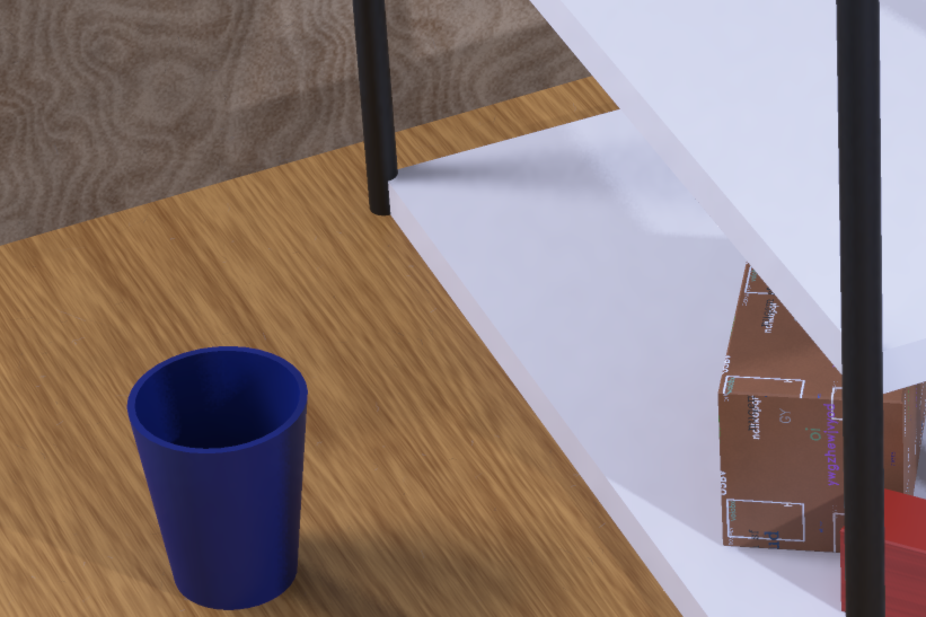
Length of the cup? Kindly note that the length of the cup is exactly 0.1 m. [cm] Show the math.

True span = 10.0 cm (your figure)
No estimate is needed, so the answer is 10.0 cm.
